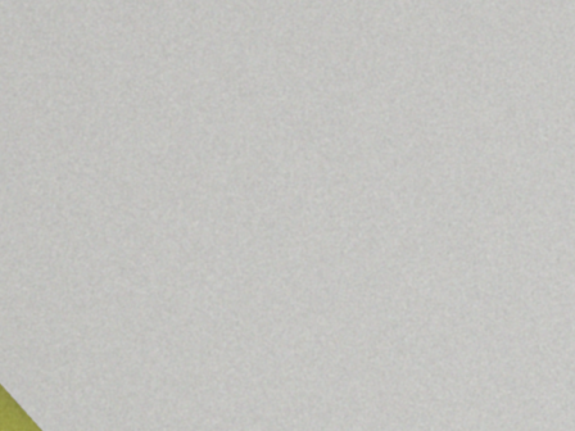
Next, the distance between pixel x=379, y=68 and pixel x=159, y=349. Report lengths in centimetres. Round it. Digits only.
5
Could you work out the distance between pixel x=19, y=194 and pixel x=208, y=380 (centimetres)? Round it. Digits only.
4
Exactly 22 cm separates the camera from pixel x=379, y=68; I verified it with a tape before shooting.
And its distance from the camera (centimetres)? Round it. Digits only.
22
